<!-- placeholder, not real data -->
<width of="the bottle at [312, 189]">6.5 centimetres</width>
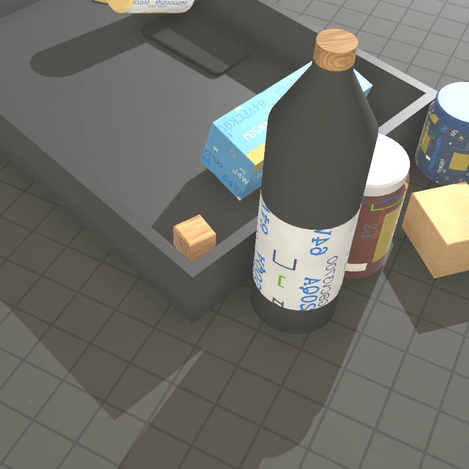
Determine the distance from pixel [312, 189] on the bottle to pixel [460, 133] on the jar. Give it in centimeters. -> About 31 centimeters
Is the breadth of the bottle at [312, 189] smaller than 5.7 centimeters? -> No
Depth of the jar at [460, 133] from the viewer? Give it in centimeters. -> About 81.8 centimeters
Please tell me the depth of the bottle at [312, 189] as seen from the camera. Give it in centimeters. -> About 58.9 centimeters
